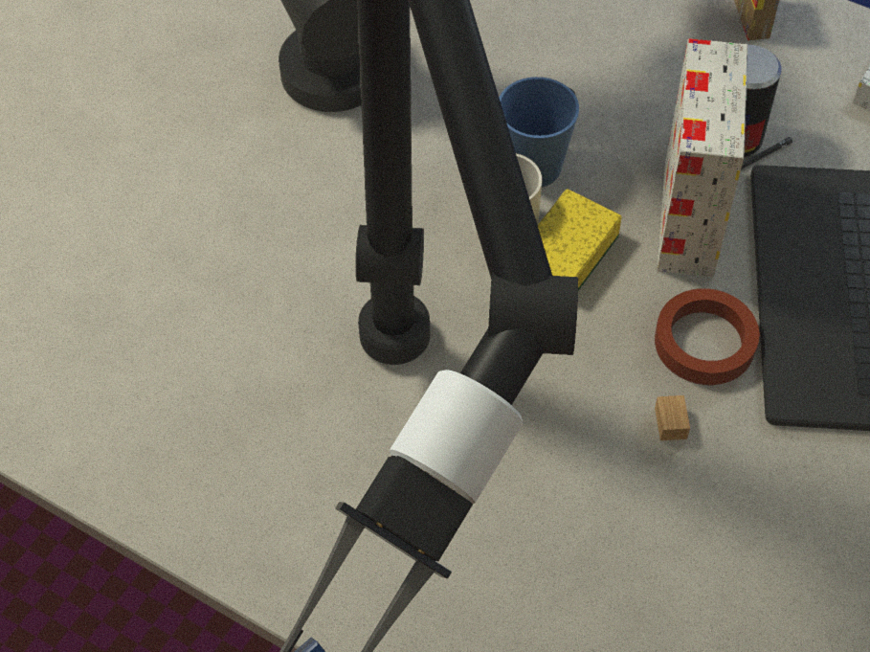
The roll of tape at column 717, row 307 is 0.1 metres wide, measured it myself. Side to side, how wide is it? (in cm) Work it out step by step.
Physical size ~ 10.0 cm (your figure)
Answer: 10.0 cm
